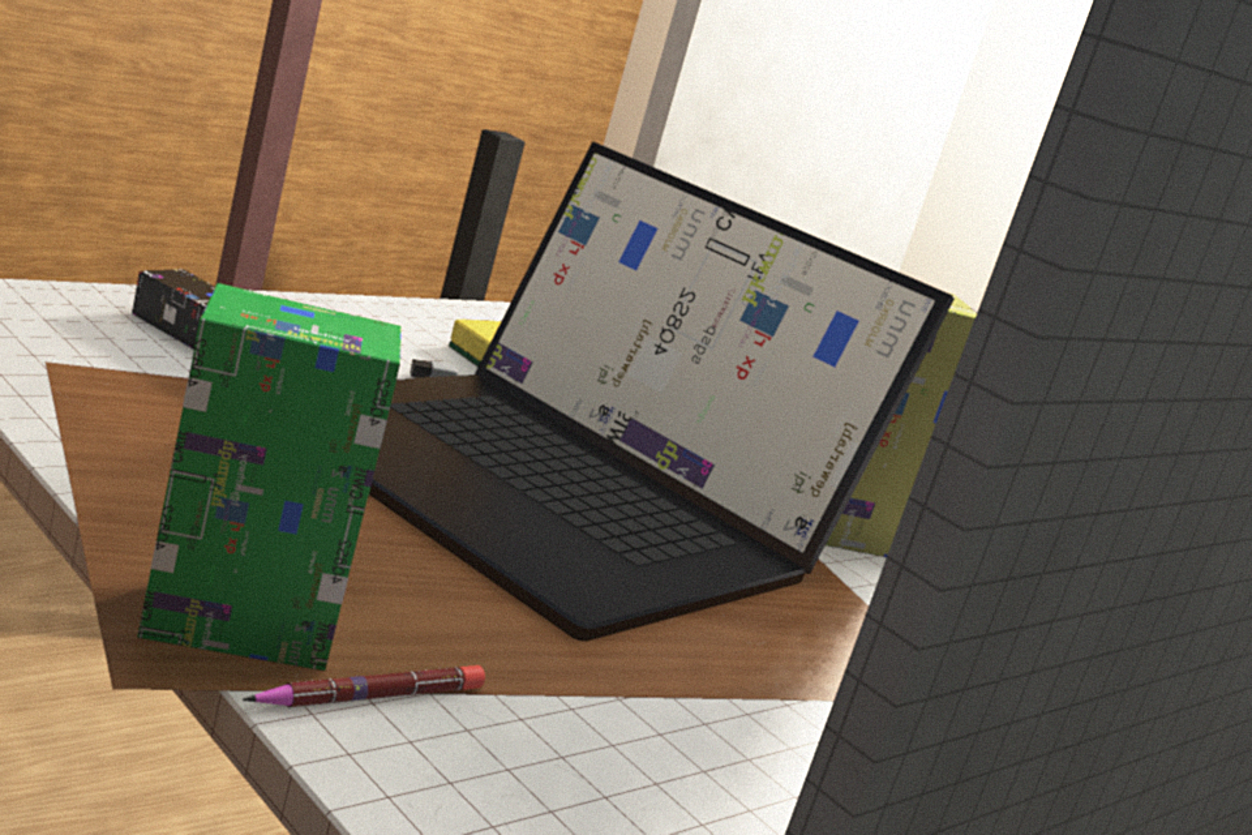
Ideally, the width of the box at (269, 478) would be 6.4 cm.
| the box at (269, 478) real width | 9.5 cm. |
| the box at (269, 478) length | 18.2 cm. |
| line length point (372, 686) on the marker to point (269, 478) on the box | 11.8 cm. |
